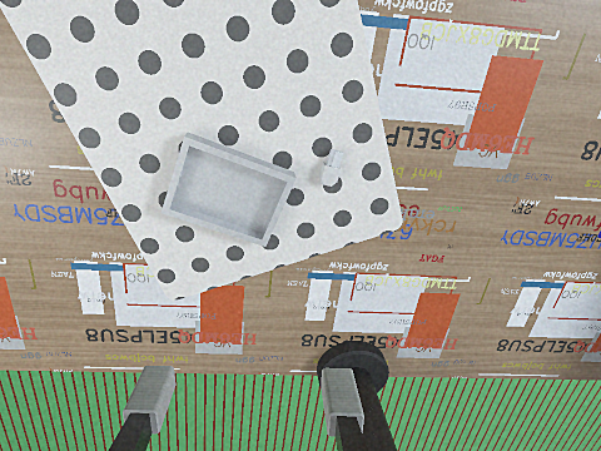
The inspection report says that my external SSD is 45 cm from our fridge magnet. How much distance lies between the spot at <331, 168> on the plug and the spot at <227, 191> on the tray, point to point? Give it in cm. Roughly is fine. A straight line from the spot at <331, 168> on the plug to the spot at <227, 191> on the tray would be 10 cm long.
